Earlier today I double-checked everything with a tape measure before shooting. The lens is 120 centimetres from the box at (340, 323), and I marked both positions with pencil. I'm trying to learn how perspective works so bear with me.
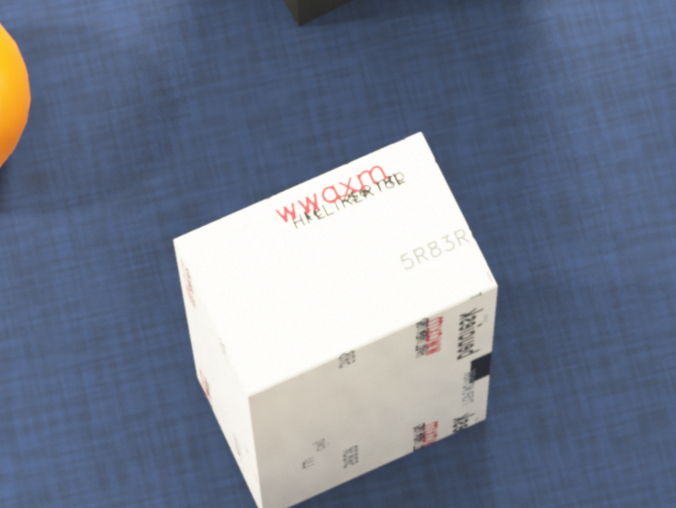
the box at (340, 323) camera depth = 120 centimetres.
